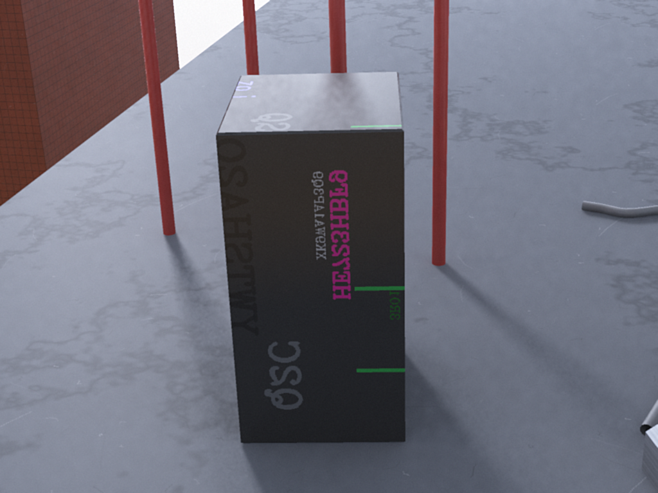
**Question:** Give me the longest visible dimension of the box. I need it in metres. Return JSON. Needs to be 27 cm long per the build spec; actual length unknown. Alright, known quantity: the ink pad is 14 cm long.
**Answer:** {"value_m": 0.145}

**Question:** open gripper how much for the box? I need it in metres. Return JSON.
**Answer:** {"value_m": 0.064}

